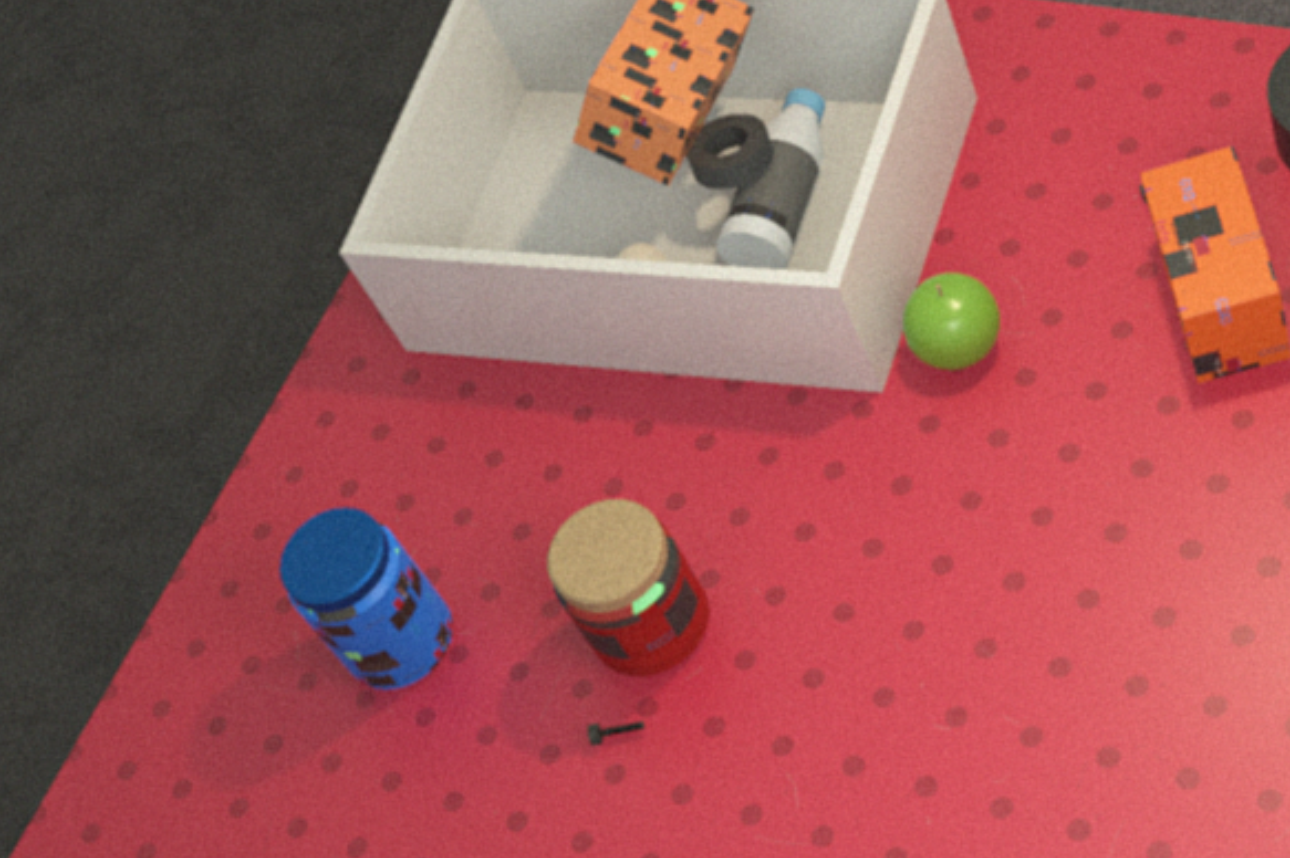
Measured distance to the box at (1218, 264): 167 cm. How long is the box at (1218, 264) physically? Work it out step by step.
Distance from the camera ~ 167.0 cm (given)
Opposite edges: (1187, 159), (1247, 367)
Apparent size = sqrt((1247 - 1187)**2 + (367 - 159)**2) = 216 px
Focal length ~ 2490 px
Physical size = distance from the camera * apparent size / focal length = 167.0 * 216 / 2490 = 14.5 cm
